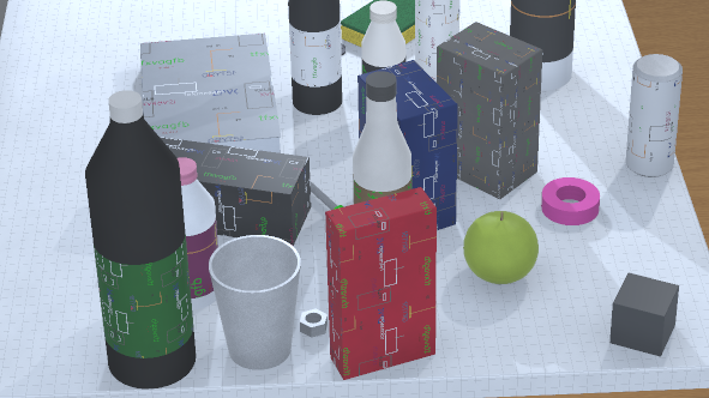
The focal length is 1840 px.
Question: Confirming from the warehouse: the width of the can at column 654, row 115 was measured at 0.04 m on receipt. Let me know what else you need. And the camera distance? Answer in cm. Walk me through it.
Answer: Real span ≈ 4.0 cm (from the question)
Endpoints: (630, 113), (677, 117)
Span in the image = √((677 − 630)² + (117 − 113)²) = 47 px
Distance from the camera = focal length × real span / span in the image = 1840 × 4.0 / 47 = 156.6 cm
